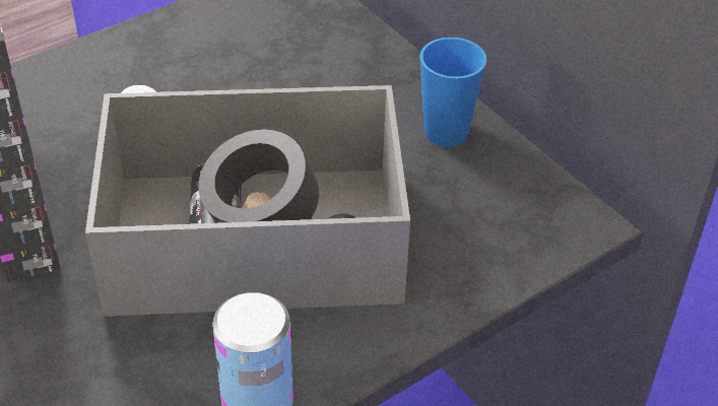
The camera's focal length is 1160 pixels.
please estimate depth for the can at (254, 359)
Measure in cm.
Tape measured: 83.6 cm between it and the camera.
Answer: 83.6
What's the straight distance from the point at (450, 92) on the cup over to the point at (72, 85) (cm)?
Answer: 39.8
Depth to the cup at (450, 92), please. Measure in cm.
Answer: 108.2
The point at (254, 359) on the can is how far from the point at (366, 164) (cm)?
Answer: 31.8
